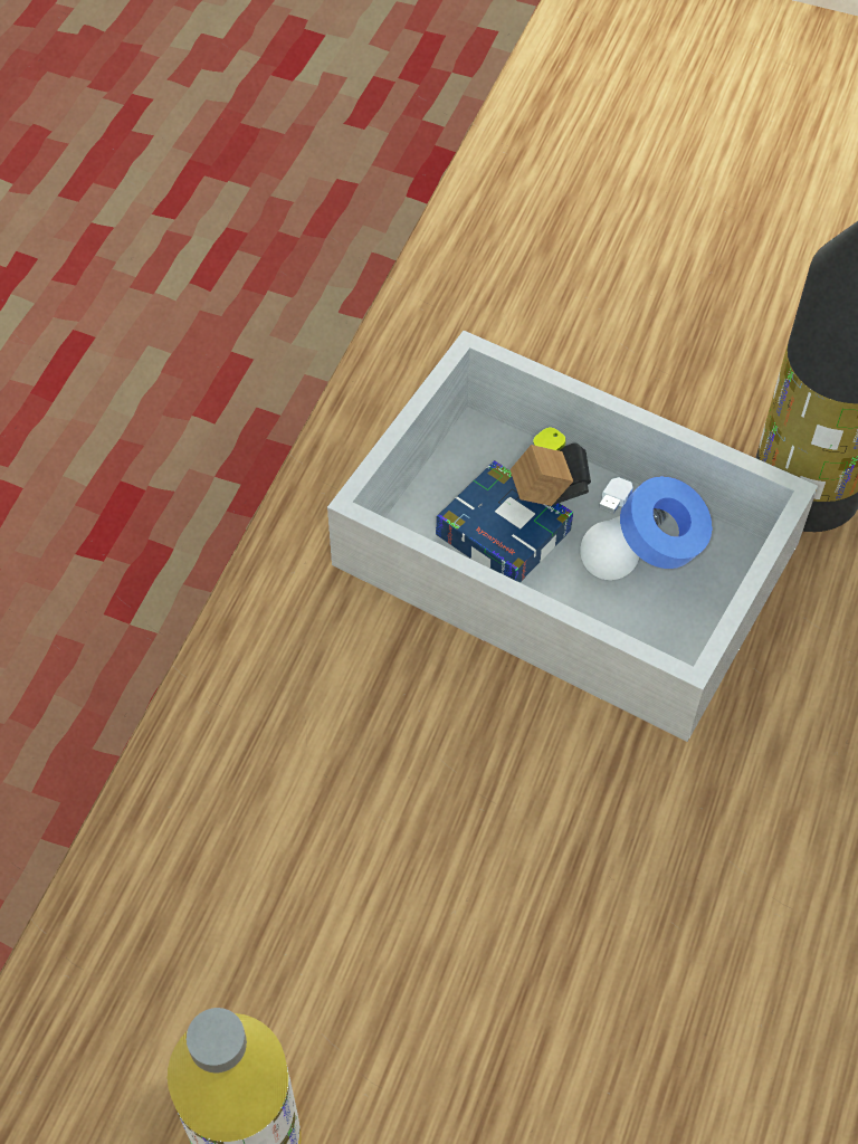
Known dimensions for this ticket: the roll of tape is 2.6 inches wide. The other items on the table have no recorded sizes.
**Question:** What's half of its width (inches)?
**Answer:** 1.3

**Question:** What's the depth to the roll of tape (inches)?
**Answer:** 47.8

